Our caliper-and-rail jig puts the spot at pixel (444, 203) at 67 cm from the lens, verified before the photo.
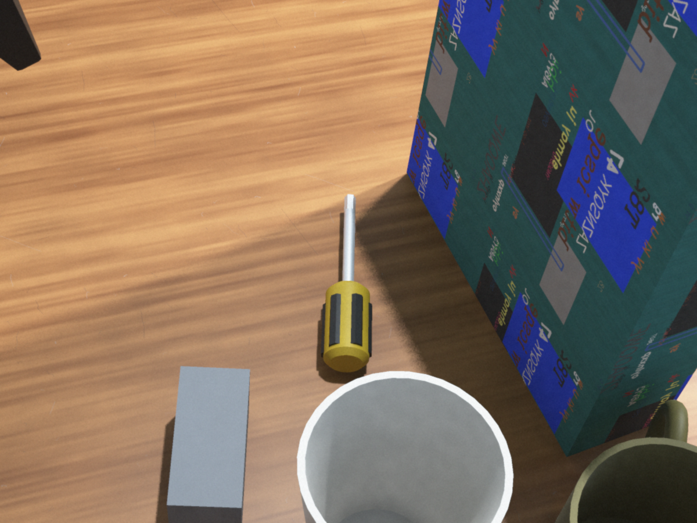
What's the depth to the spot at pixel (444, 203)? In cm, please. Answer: 67 cm
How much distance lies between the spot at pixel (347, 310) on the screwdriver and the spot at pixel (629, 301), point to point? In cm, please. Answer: about 16.8 cm
